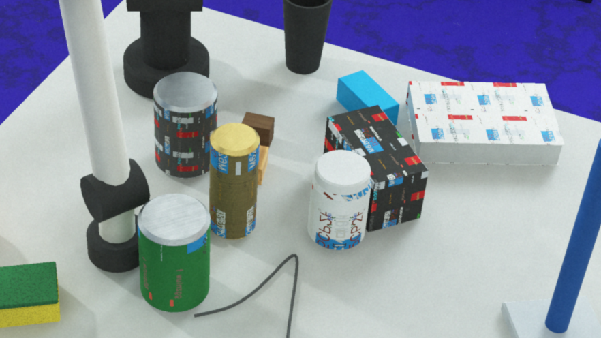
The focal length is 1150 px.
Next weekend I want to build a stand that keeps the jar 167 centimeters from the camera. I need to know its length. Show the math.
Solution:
Depth ≈ 126.0 cm
Endpoints: (333, 248), (345, 150)
Size in the image = √((345 − 333)² + (248 − 150)²) = 99 px
True size = depth × size in the image ÷ focal length = 126.0 × 99 ÷ 1150 = 10.8 cm
